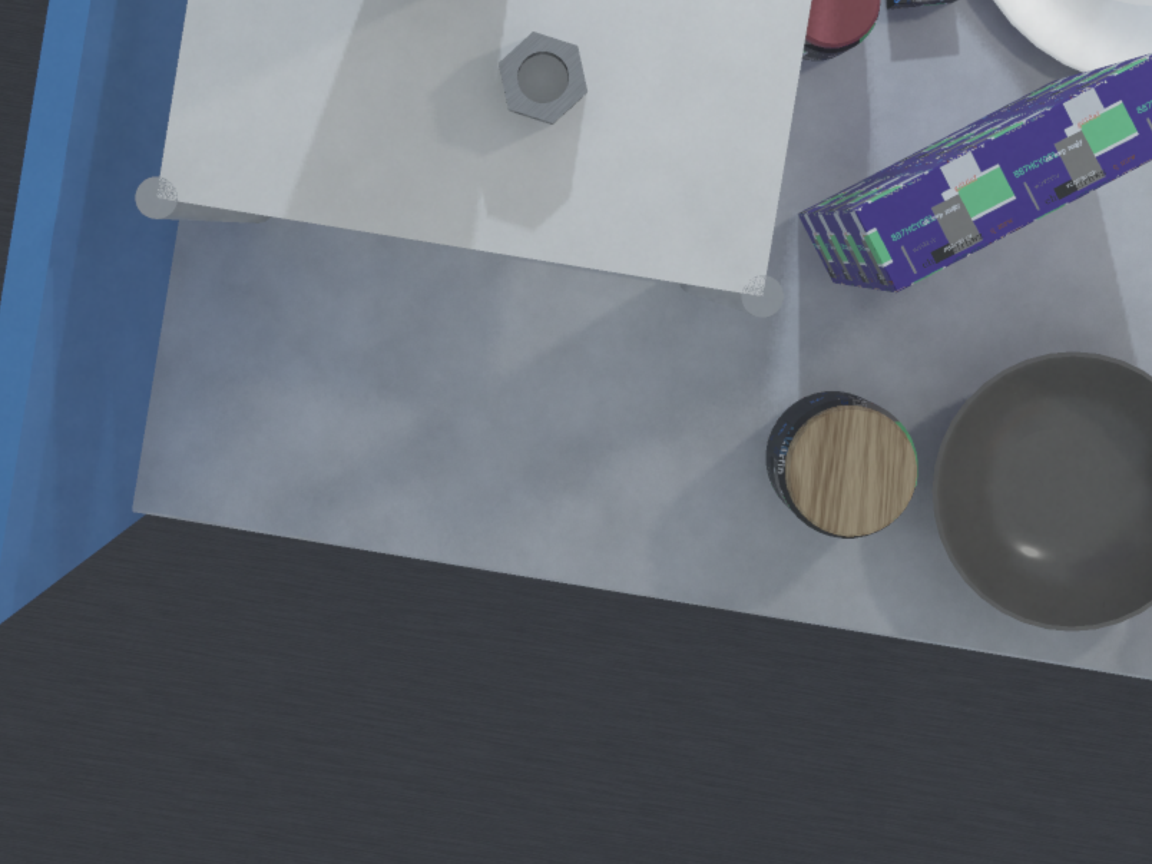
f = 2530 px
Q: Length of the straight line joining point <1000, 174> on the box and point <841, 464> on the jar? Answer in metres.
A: 0.26
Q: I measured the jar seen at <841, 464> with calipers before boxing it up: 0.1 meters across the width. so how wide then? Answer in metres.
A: 0.1
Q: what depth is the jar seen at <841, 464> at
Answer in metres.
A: 1.64
